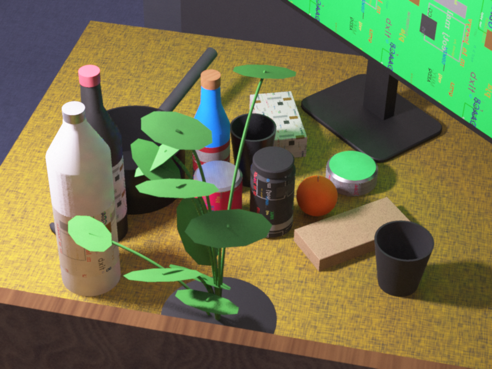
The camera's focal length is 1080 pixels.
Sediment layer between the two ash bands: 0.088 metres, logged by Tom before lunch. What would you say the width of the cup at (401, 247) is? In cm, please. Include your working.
Depth ≈ 156.3 cm
Opposite edges: (375, 258), (429, 258)
Span in the image = 429 − 375 = 54 px
Actual span = depth × span in the image ÷ focal length = 156.3 × 54 ÷ 1080 = 7.8 cm
